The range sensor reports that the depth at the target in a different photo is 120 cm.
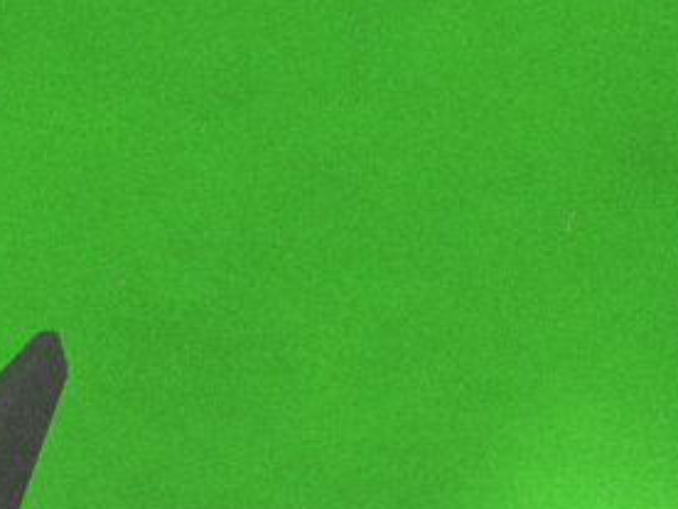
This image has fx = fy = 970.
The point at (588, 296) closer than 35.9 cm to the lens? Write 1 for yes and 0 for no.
1
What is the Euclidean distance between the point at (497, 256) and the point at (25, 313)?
13.3 cm
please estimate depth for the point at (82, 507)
33.4 cm
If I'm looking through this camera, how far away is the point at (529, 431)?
29.5 cm
